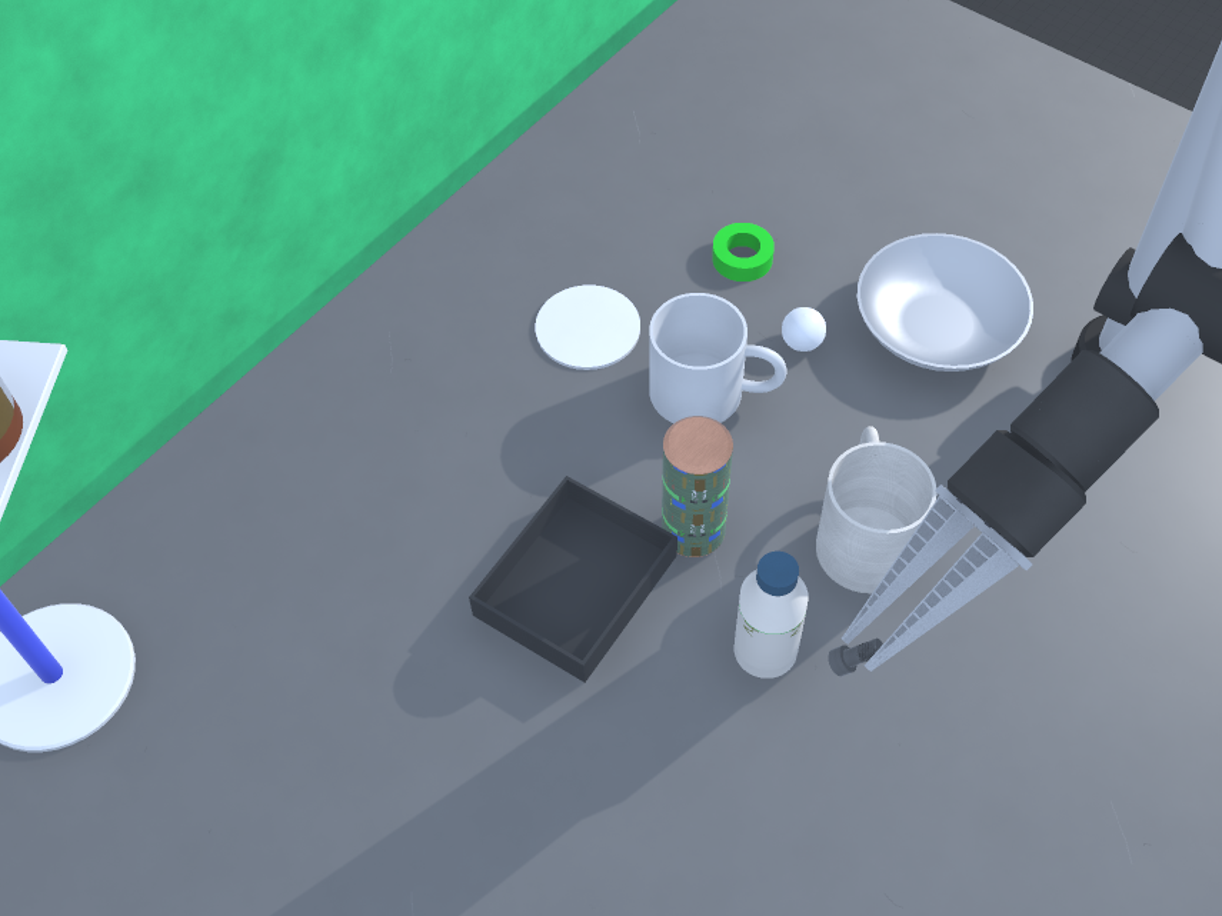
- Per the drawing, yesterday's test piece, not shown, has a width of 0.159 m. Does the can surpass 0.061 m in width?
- No
